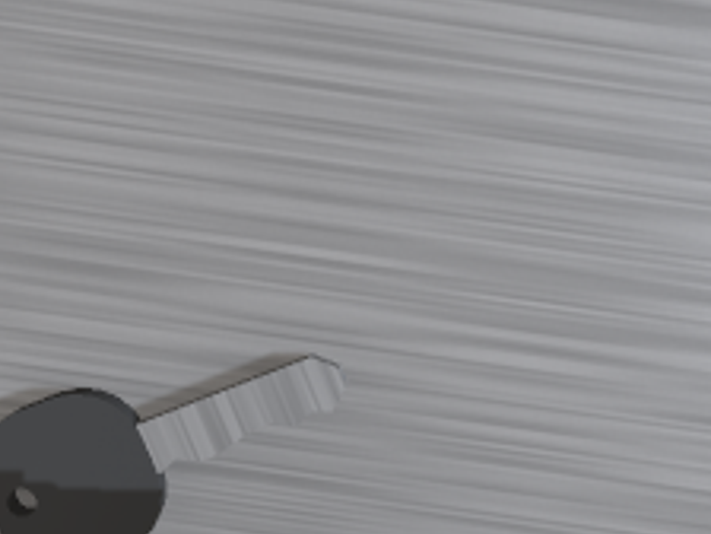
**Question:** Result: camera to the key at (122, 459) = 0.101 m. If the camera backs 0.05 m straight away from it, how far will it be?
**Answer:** Going by the figure you gave, it's 0.151 m.

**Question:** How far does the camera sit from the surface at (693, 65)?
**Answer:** It's 0.098 m away.

